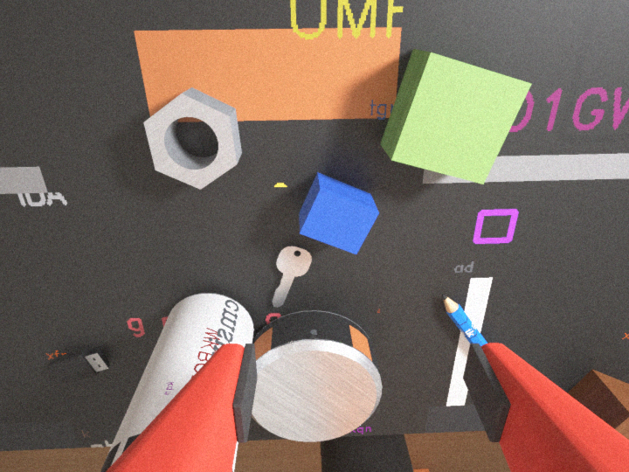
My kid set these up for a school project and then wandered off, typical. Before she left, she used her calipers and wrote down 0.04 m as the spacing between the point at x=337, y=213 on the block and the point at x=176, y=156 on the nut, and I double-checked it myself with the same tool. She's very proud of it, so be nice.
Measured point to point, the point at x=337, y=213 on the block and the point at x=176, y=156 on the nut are 0.04 m apart.
